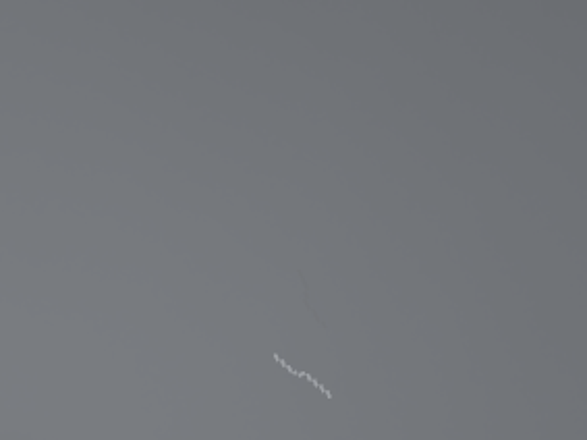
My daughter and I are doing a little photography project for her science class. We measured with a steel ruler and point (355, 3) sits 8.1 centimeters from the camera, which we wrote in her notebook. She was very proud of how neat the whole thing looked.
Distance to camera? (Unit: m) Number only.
0.081
